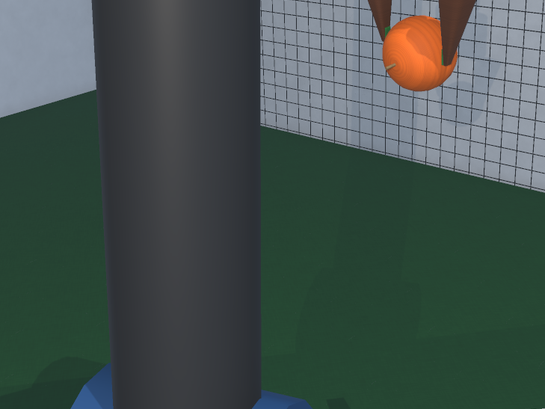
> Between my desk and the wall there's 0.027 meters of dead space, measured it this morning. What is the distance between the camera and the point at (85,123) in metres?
3.727 meters
